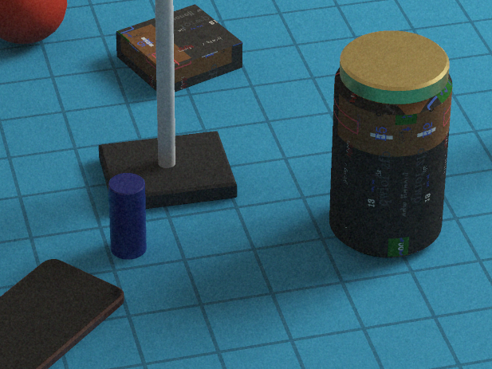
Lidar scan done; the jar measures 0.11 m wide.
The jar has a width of 0.11 m.
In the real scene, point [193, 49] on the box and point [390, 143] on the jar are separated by 0.4 m, point to point.
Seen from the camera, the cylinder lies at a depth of 2 m.
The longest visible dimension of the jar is 0.22 m.
